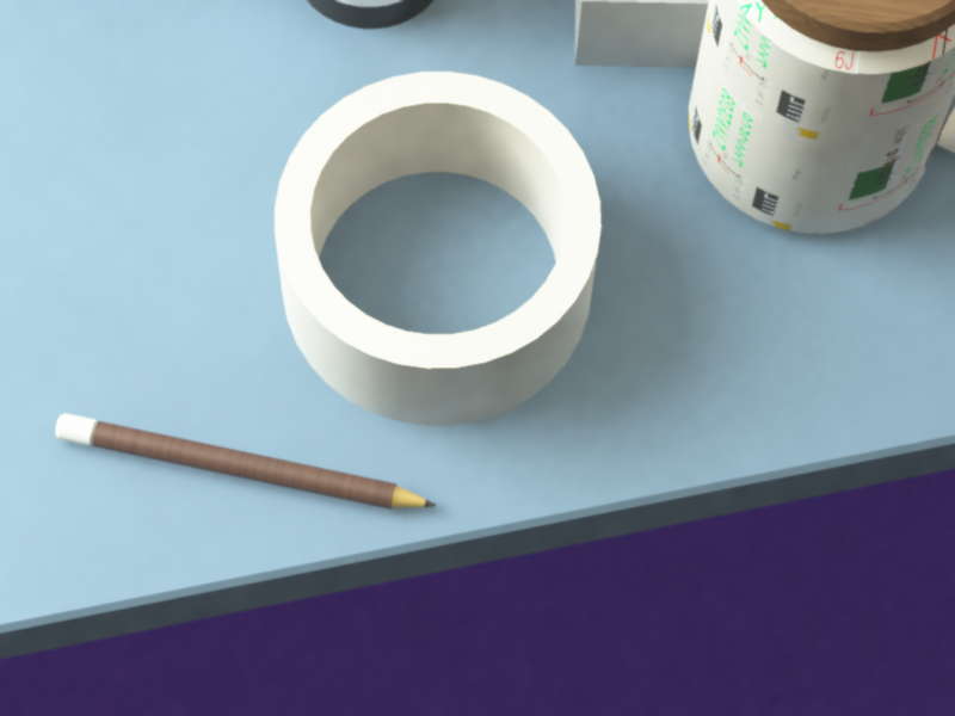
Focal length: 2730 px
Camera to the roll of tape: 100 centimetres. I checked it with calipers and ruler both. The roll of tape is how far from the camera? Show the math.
Depth ≈ 100.0 cm (your figure)
There's nothing to calculate: the depth is 100.0 cm.
